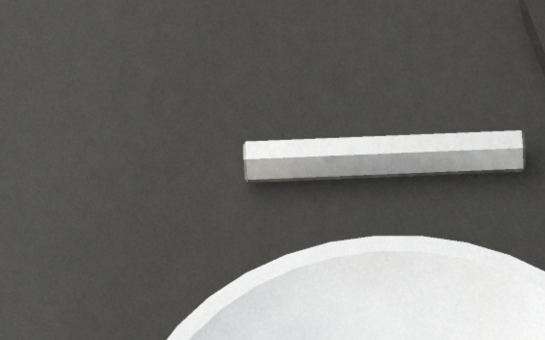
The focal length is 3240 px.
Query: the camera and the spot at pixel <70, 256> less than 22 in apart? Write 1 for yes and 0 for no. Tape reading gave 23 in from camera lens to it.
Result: 0
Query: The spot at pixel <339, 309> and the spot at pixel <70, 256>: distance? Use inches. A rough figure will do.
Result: around 2 in
